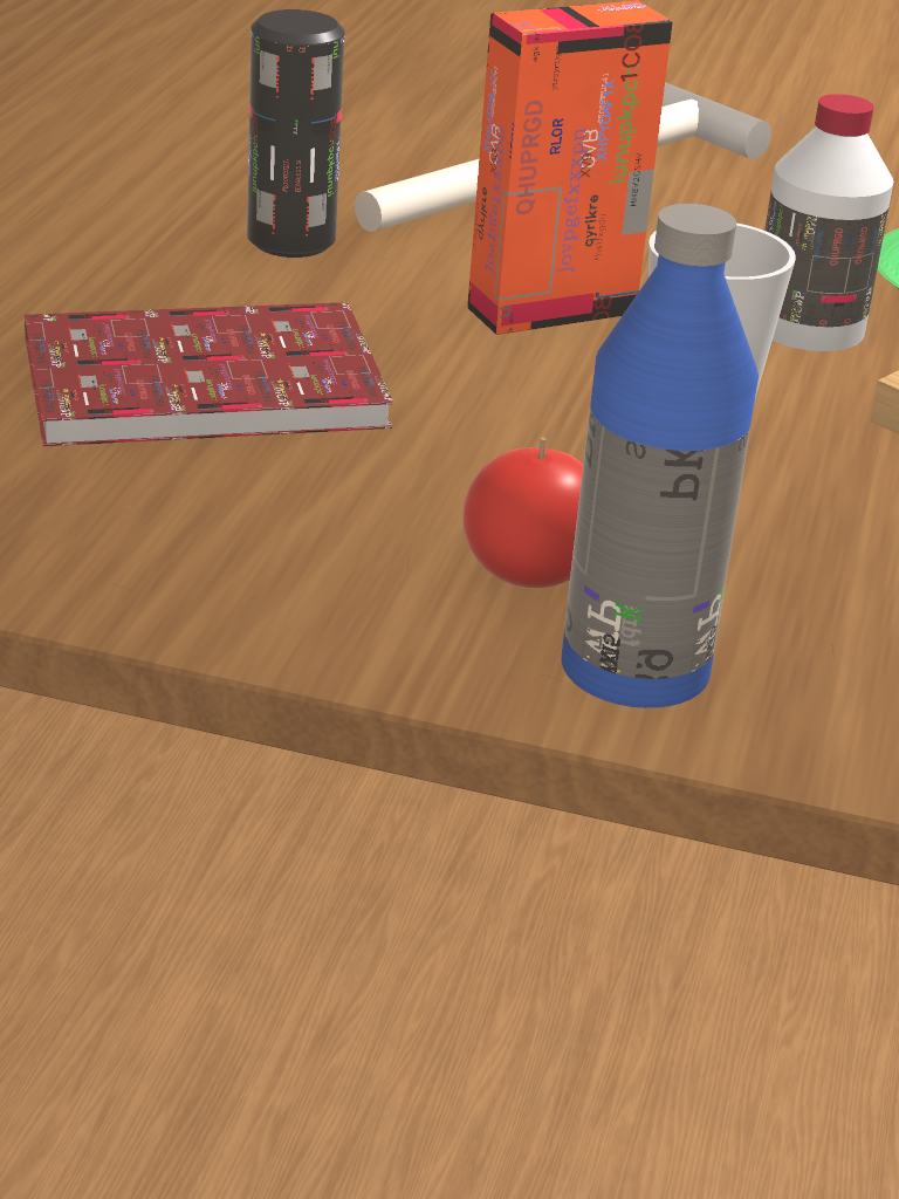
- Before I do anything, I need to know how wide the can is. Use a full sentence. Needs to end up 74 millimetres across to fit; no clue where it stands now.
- In reality, the can is 52 millimetres wide.
